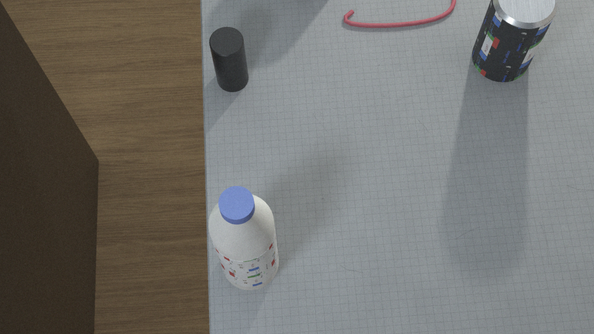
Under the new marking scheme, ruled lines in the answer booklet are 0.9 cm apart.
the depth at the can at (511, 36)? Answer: about 82.3 cm
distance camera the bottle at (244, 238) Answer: about 69.2 cm
